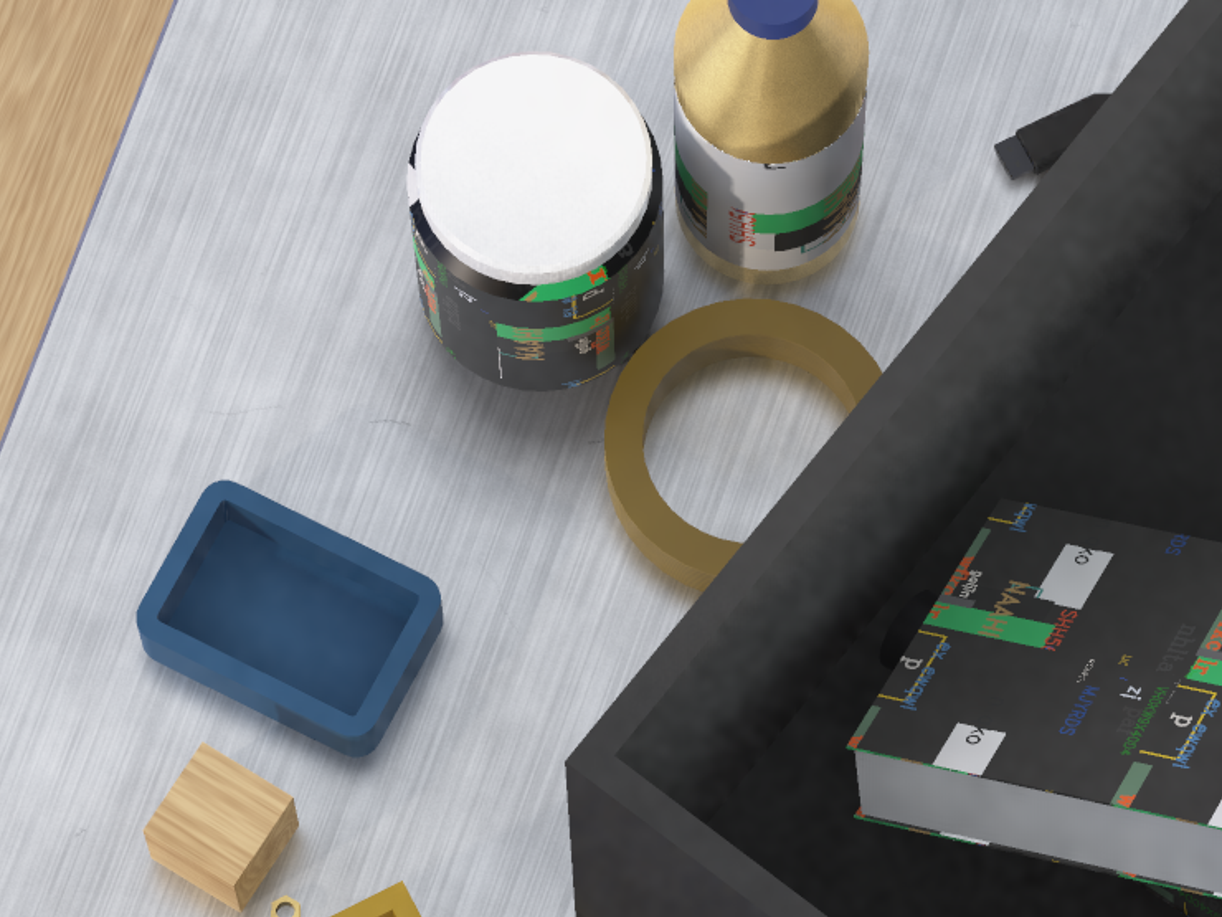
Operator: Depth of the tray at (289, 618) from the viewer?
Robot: ~2.37m.
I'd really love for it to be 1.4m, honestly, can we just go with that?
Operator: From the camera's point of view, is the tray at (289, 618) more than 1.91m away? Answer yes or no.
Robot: Yes.
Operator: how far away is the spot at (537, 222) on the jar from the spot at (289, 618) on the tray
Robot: ~0.18m.
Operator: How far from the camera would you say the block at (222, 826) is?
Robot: ~2.31m.
